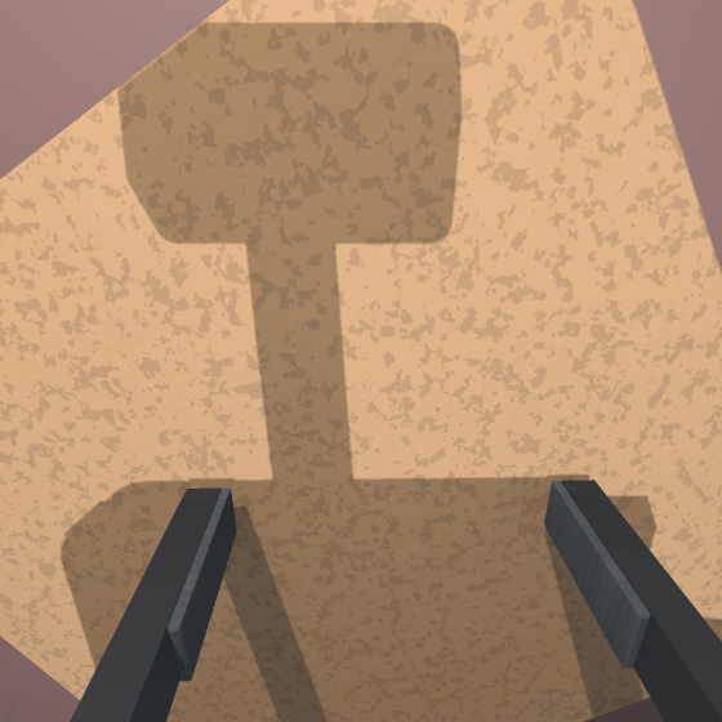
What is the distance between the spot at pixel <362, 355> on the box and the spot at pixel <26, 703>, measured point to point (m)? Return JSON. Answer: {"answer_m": 0.309}
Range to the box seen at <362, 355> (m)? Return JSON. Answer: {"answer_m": 0.109}
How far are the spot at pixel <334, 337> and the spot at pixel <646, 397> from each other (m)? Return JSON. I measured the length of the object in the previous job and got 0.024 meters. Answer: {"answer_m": 0.078}
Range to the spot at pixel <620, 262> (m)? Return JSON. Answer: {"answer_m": 0.101}
